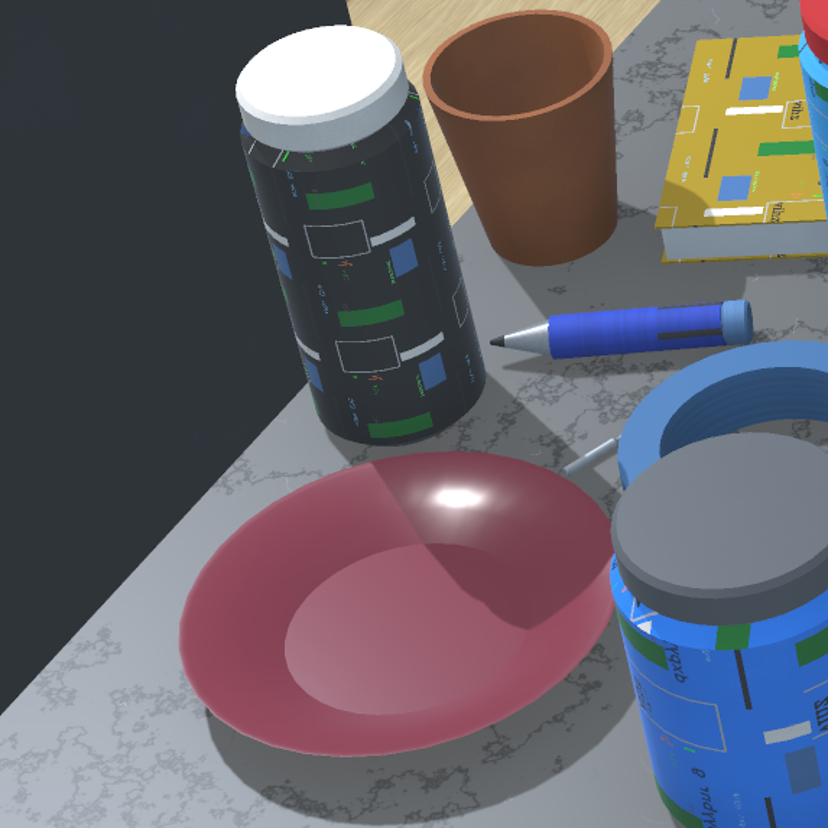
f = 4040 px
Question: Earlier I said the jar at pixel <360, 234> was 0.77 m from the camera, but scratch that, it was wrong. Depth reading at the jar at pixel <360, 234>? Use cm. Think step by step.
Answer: True size: about 6.2 cm
Edges: (273, 258), (447, 214)
Size in the image = sqrt((447 - 273)^2 + (258 - 214)^2) = 179 px
Depth = focal length * true size / size in the image = 4040 * 6.2 / 179 = 139.9 cm
